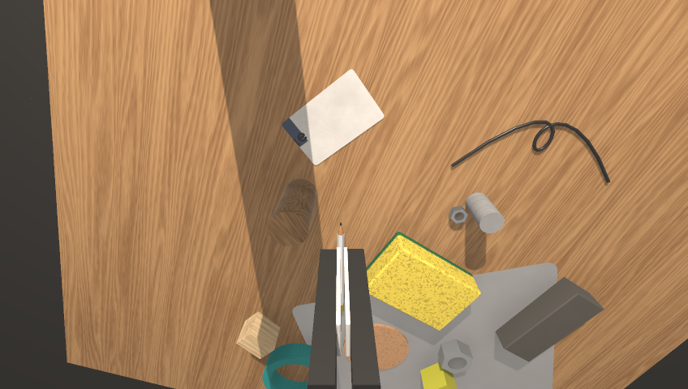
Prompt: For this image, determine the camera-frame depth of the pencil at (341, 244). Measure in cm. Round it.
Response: 35

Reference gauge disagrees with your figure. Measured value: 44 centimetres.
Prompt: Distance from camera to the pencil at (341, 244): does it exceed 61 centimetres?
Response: No.

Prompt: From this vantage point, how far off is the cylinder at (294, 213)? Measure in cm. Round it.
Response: 33

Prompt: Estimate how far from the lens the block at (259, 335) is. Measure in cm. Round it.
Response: 49

